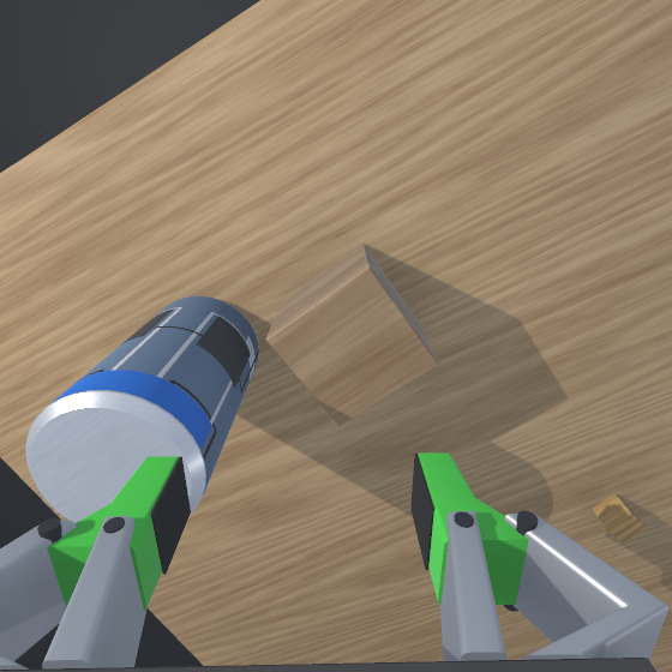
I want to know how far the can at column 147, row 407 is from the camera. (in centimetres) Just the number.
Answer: 15.2
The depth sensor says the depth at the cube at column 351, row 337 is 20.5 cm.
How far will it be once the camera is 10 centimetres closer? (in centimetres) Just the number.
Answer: 10.5
